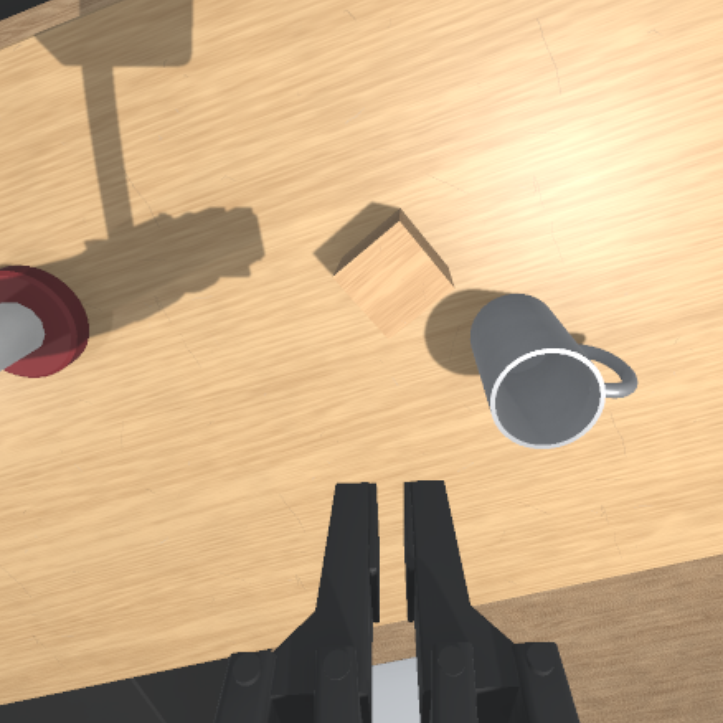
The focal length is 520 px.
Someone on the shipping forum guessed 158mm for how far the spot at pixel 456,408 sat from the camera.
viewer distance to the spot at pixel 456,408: 444mm
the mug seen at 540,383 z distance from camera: 392mm
